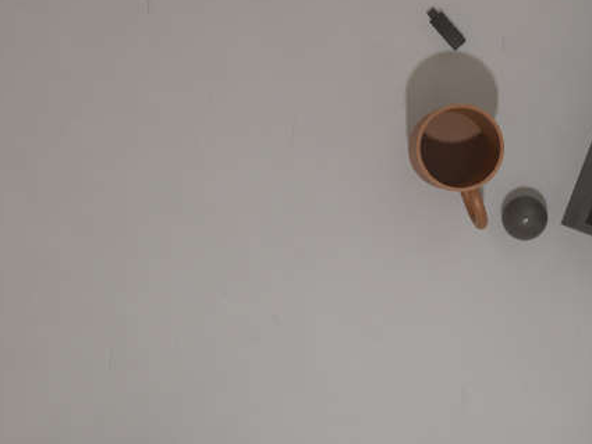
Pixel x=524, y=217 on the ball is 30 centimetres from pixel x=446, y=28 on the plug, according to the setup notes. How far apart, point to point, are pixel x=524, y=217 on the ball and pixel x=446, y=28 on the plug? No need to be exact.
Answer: 30 centimetres
